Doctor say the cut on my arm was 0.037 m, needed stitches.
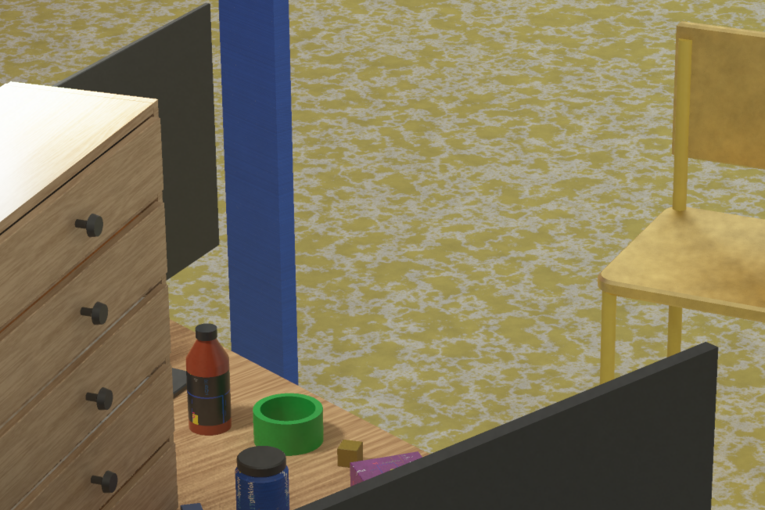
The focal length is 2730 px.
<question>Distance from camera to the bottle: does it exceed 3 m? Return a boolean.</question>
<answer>True</answer>
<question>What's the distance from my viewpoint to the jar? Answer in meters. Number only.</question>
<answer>3.42</answer>
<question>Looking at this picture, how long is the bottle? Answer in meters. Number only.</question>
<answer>0.16</answer>
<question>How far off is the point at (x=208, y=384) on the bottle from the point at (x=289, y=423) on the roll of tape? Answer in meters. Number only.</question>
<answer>0.13</answer>
